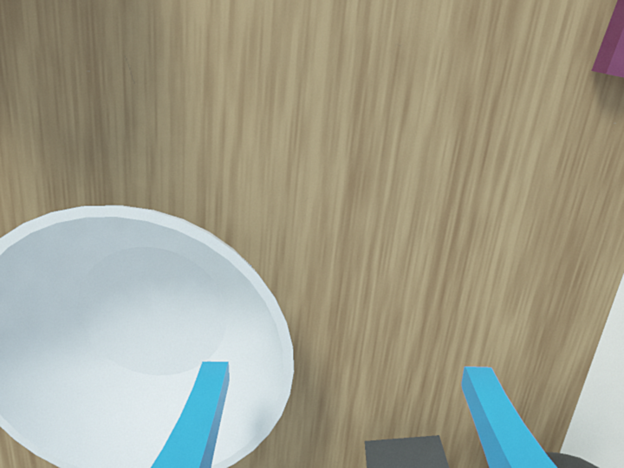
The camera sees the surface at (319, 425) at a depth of 205 millimeters.
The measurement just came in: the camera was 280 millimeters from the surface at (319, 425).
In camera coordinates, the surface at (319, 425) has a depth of 280 millimeters.
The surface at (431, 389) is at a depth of 271 millimeters.
